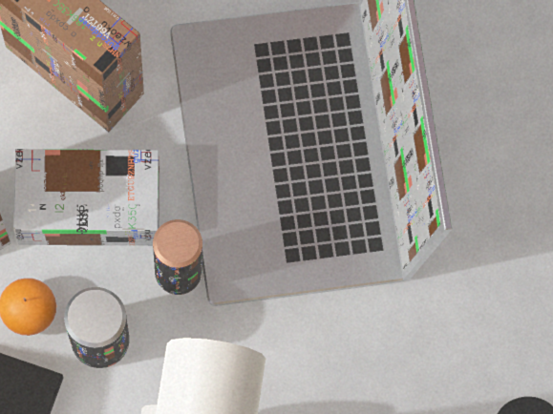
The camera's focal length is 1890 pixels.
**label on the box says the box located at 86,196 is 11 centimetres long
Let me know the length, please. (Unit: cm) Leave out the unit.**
11

